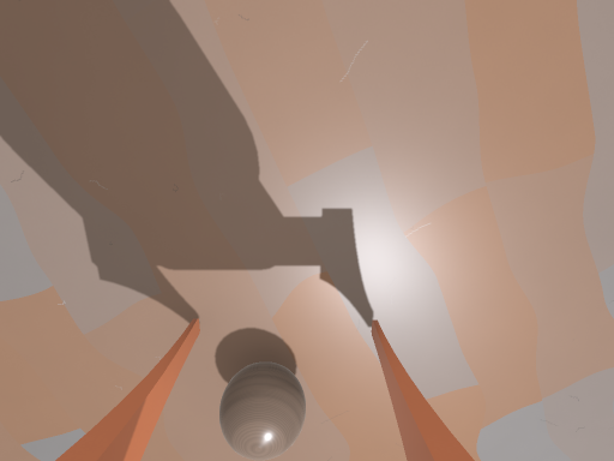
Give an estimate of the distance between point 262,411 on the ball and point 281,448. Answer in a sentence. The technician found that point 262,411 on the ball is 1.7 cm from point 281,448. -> Going straight from point 262,411 on the ball to point 281,448 covers 1.7 cm.
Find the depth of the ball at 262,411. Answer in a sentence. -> Measured from the camera, the ball at 262,411 is 11.8 cm away.
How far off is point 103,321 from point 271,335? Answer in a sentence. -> The distance from point 271,335 to point 103,321 is 7.4 cm.
